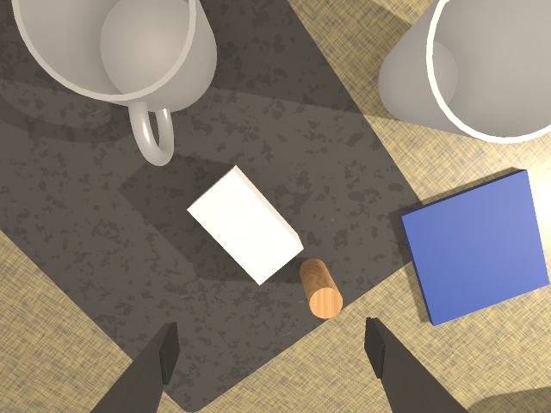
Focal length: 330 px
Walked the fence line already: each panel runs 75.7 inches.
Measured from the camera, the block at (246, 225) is 9.3 inches away.
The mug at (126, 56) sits 9.4 inches from the camera.
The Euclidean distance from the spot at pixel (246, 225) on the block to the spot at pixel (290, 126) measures 3.4 inches.
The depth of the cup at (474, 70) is 9.4 inches.
